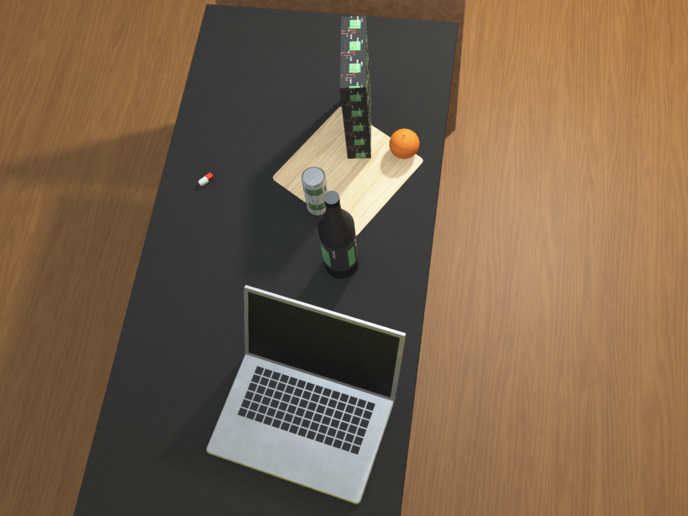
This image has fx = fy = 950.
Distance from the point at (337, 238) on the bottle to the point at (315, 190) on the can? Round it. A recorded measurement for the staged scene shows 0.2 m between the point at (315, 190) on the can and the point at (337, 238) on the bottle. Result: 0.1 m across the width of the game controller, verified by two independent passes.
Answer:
0.2 m
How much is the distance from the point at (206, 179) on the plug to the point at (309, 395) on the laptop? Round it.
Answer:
~0.7 m
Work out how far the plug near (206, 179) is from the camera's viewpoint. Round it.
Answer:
~2.5 m
